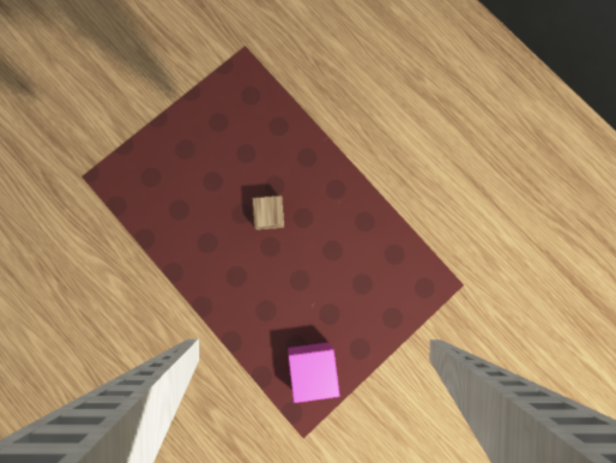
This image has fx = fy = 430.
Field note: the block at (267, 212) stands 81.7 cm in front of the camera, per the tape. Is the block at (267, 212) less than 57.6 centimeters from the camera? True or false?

False.

